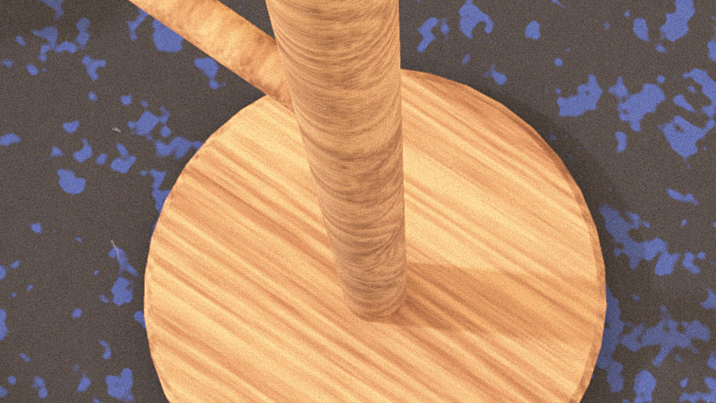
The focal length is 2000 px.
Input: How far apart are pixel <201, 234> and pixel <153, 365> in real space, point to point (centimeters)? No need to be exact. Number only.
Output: 5
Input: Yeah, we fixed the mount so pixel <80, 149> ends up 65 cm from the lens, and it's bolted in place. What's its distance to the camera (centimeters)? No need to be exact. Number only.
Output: 65
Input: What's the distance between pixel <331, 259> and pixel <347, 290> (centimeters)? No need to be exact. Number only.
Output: 6
